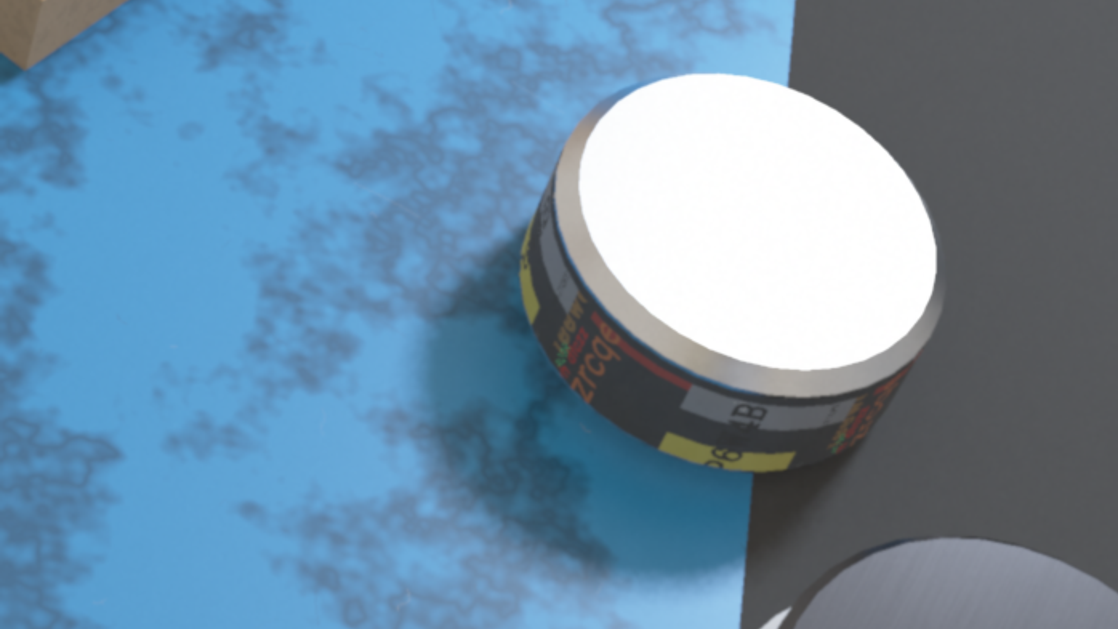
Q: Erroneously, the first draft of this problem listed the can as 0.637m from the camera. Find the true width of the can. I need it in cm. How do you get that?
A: Depth ≈ 66.5 cm
Opposite edges: (549, 182), (913, 364)
Apparent size = √((913 − 549)² + (364 − 182)²) = 407 px
Focal length ≈ 3280 px
True size = depth × apparent size ÷ focal length = 66.5 × 407 ÷ 3280 = 8.3 cm
